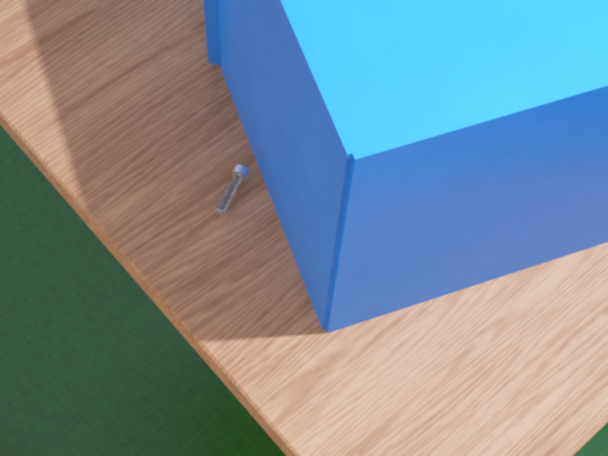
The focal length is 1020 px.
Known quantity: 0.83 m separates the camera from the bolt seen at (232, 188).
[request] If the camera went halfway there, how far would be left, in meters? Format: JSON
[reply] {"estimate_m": 0.415}
